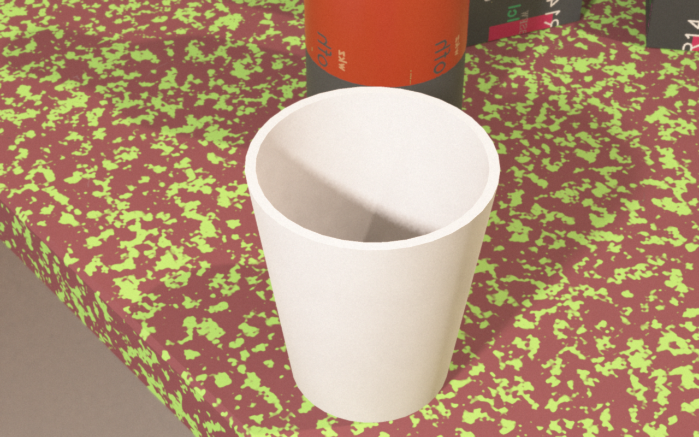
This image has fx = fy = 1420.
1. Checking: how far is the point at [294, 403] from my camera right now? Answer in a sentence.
The depth is 17.7 inches.
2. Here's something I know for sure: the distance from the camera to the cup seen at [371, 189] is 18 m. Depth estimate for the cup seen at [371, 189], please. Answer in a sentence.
18 m can't be right. It looks like about 17.8 inches.
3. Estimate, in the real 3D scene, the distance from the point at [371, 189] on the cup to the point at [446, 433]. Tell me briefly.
3.1 inches or so.
